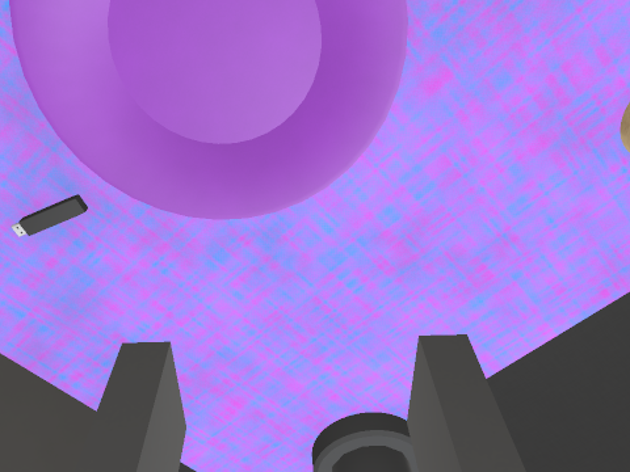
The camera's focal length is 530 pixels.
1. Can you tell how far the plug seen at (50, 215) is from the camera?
30.3 centimetres
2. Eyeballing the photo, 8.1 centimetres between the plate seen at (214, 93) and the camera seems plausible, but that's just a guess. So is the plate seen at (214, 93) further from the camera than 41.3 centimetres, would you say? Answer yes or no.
no
